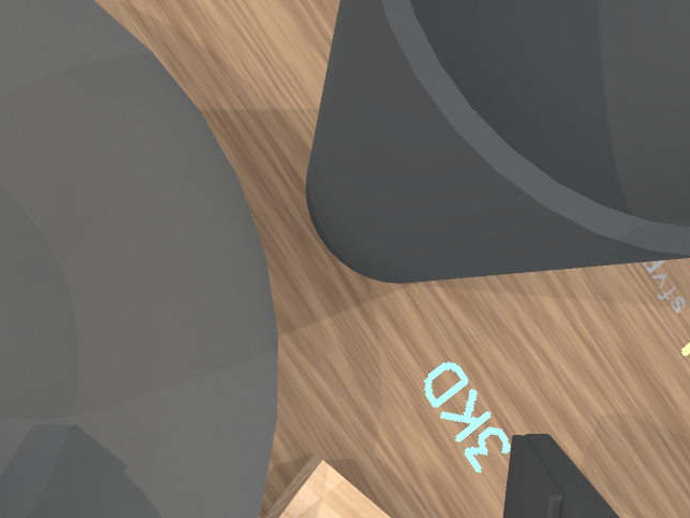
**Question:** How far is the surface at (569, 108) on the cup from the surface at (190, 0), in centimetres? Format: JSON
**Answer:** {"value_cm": 9.8}

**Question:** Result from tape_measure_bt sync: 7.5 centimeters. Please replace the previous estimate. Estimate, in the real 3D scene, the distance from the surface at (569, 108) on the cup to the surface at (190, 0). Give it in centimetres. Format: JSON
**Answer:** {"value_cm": 7.5}

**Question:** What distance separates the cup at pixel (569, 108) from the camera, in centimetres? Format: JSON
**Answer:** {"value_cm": 9.2}

